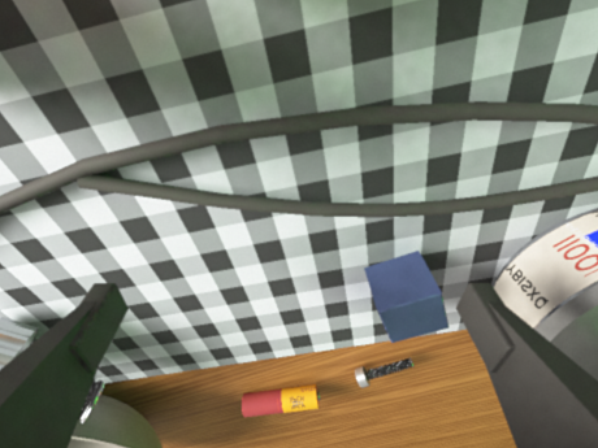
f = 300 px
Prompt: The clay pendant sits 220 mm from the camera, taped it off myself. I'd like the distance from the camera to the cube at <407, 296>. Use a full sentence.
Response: The range from the camera to the cube at <407, 296> is 119 mm.

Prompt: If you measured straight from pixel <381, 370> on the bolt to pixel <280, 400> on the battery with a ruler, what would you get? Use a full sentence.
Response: A string stretched from pixel <381, 370> on the bolt to pixel <280, 400> on the battery would measure 68 mm.

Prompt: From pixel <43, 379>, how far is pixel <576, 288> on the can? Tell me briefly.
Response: Straight-line distance, pixel <576, 288> on the can to pixel <43, 379>: 162 mm.

